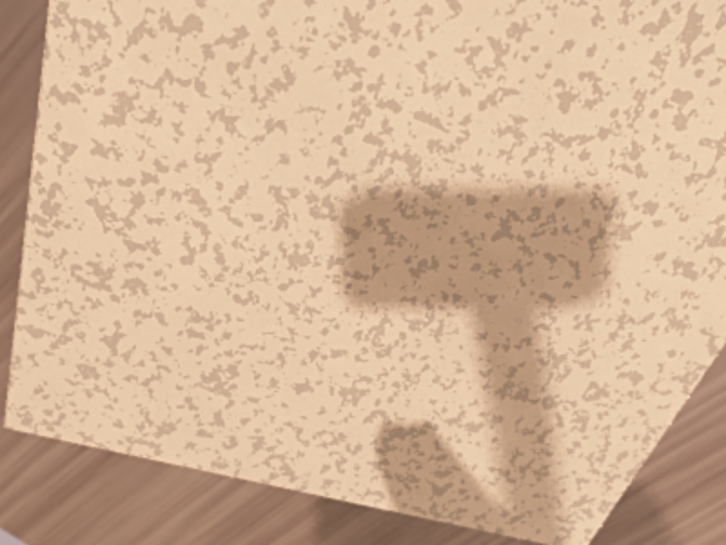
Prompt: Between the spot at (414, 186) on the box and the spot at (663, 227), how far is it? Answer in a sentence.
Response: From the spot at (414, 186) on the box to the spot at (663, 227) it is 6 centimetres.

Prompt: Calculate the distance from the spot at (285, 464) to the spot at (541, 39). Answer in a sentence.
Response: Measured in 3D, the distance from the spot at (285, 464) to the spot at (541, 39) is 12.5 centimetres.

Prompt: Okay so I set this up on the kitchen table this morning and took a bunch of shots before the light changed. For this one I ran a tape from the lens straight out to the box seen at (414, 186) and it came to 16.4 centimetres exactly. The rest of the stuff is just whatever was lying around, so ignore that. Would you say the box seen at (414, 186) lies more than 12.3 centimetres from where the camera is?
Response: Yes.

